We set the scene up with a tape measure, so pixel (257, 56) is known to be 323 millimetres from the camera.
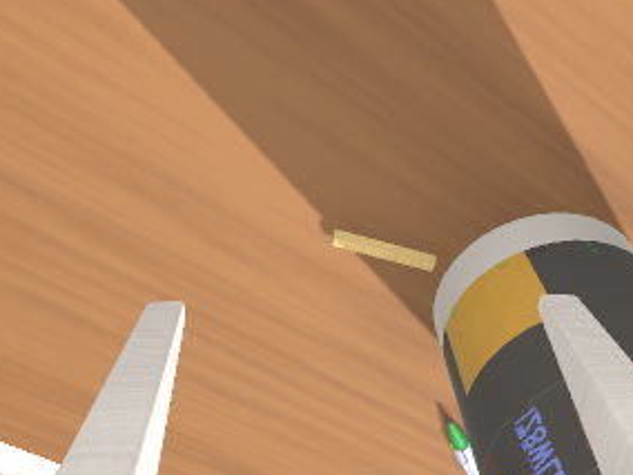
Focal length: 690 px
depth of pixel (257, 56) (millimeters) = 323
